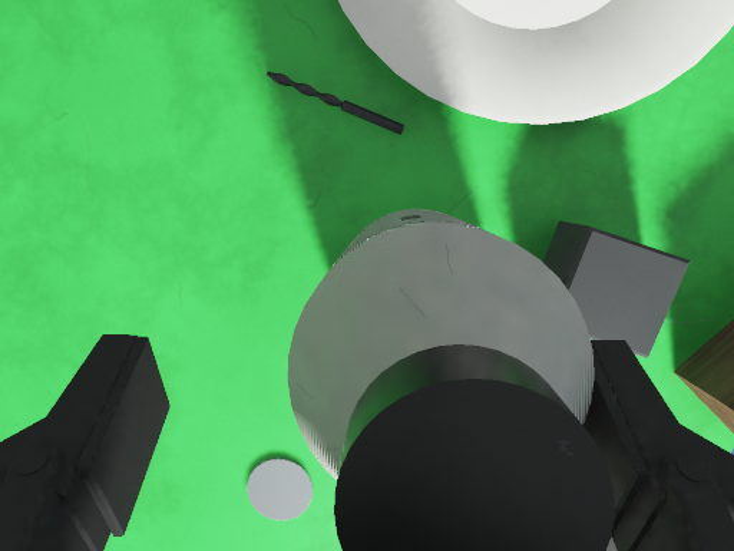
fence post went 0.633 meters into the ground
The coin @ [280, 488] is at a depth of 0.211 meters.
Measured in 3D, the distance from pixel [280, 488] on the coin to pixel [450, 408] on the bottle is 0.173 meters.
